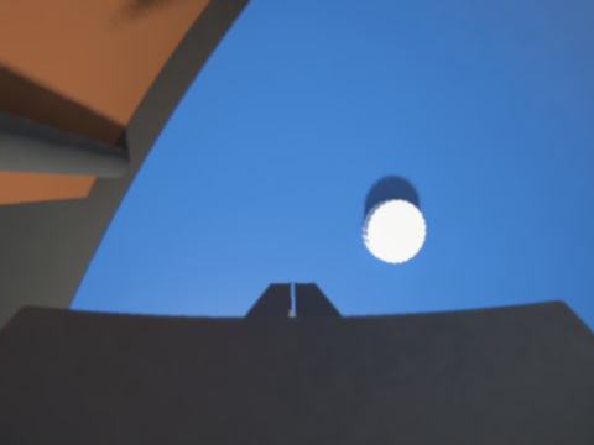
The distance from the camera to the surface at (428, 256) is 314 mm.
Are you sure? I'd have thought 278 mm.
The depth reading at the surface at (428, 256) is 314 mm.
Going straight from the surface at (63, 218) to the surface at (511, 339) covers 1241 mm.
